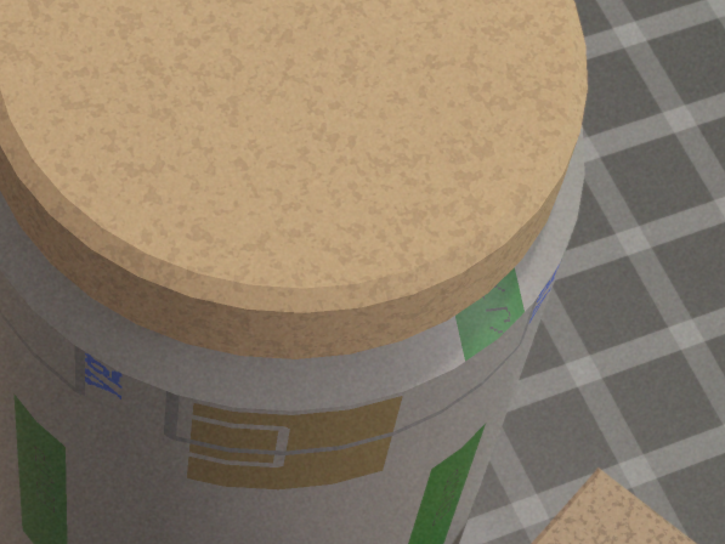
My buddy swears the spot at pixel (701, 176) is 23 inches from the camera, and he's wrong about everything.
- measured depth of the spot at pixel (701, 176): 17.6 inches.
